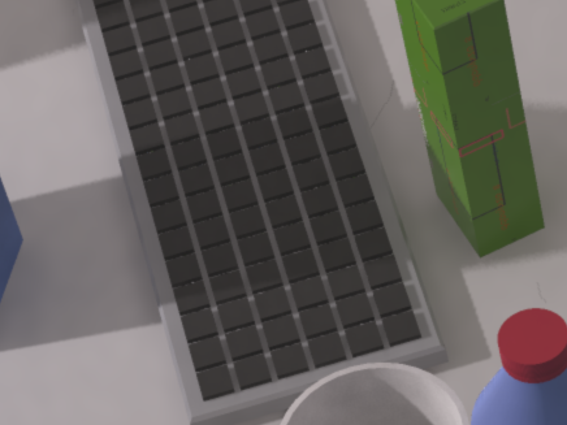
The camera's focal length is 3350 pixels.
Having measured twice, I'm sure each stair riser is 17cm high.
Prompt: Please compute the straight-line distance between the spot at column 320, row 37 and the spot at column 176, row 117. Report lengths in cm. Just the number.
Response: 9

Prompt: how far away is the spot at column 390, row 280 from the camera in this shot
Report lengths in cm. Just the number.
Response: 166

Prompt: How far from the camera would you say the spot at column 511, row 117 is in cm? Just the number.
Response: 162

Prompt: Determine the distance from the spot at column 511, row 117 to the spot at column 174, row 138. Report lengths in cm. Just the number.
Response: 21

